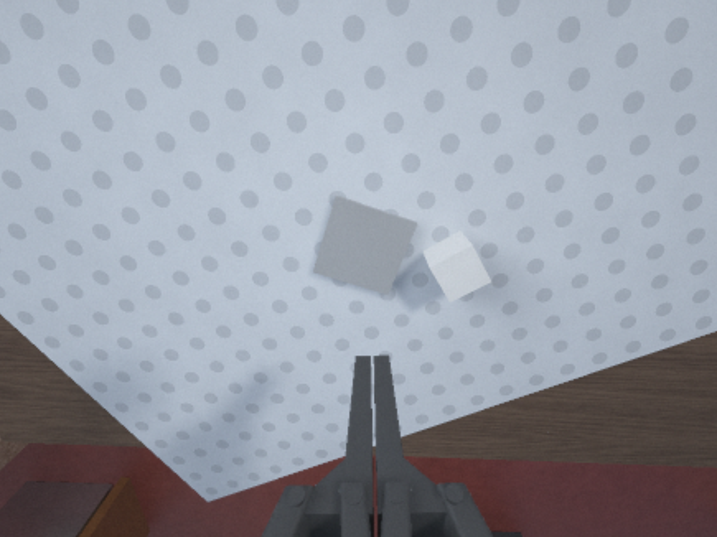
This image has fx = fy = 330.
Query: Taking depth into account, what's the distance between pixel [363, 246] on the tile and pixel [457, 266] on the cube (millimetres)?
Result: Approximately 59 millimeters.
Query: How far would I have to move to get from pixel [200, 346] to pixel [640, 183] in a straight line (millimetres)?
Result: roughly 313 millimeters
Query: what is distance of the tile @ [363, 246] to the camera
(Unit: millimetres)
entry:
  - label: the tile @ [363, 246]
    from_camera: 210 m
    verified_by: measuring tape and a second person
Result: That 210 m doesn't fit this picture. I'd estimate 210 millimeters.
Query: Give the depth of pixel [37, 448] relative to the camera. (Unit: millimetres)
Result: Maybe 1573 millimeters.
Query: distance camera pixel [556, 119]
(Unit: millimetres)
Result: Estimated at 180 millimeters.
